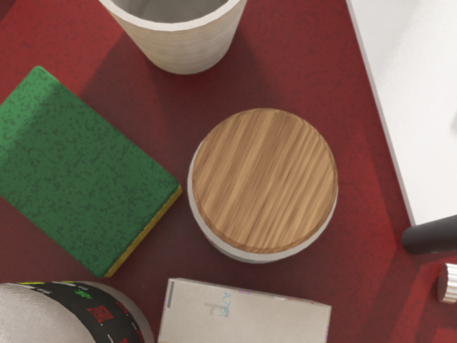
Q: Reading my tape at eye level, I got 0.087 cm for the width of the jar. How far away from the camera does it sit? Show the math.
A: 0.087 cm can't be right, so I'll go by the picture.
Real span ≈ 6.3 cm
Edge pixels: (192, 211), (334, 158)
Span in the image = √((334 − 192)² + (211 − 158)²) = 152 px
Focal length ≈ 780 px
Distance = focal length × real span / span in the image = 780 × 6.3 / 152 = 32.3 cm
